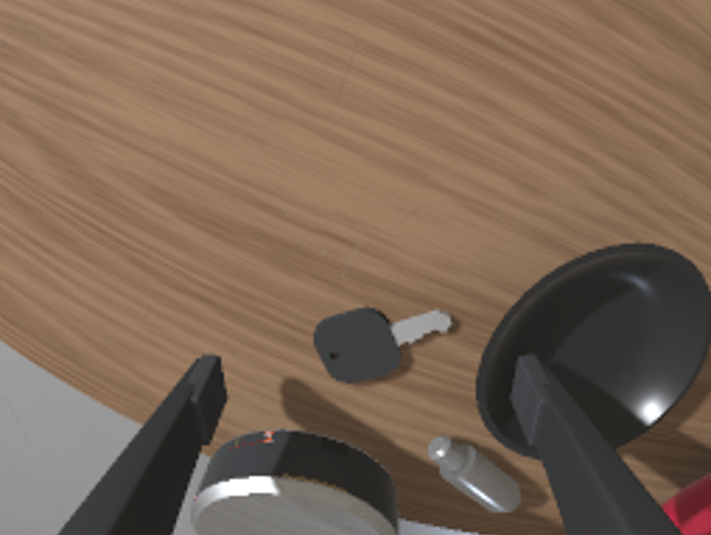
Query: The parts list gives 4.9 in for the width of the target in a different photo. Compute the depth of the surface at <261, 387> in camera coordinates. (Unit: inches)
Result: 7.2
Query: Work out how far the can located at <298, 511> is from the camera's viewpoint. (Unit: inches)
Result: 6.3
